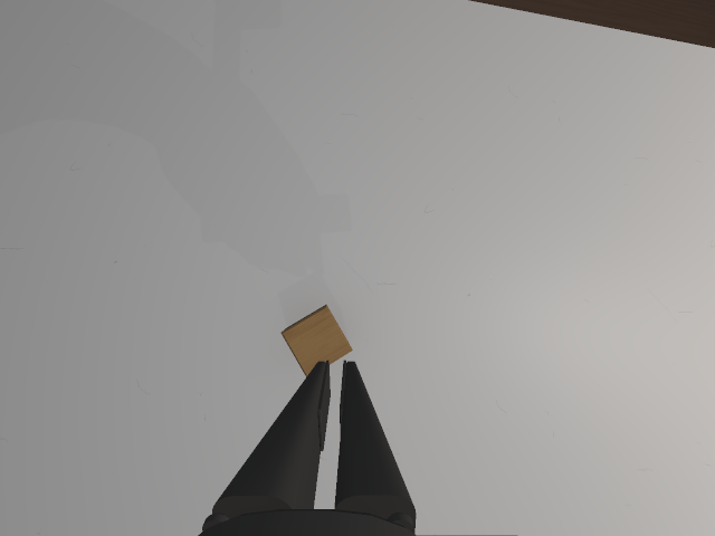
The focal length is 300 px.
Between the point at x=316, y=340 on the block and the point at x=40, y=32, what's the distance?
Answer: 27.1 cm
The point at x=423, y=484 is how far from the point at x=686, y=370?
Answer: 21.6 cm
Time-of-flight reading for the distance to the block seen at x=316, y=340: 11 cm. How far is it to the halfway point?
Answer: 5.5 cm
